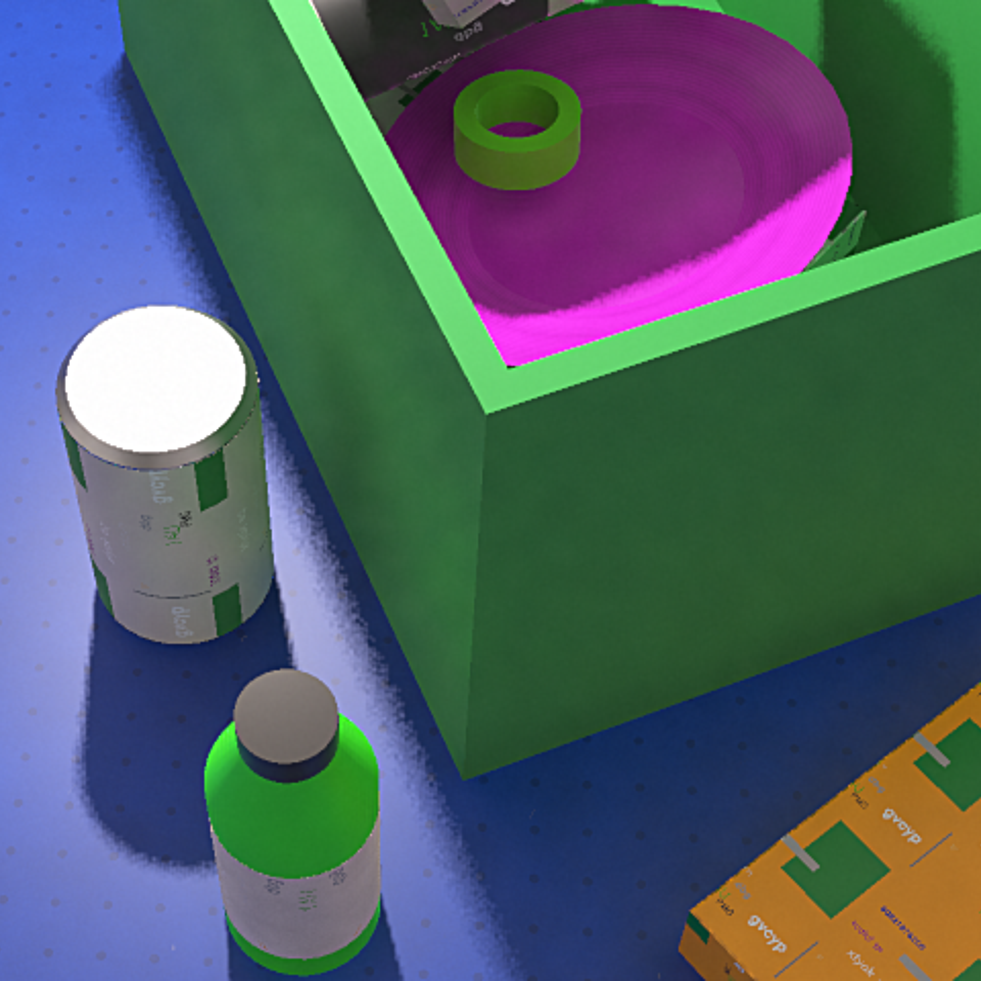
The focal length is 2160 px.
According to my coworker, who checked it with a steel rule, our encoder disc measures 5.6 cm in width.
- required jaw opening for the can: 6.3 cm.
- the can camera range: 68.6 cm.
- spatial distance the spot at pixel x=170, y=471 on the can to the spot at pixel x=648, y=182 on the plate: 24.7 cm.
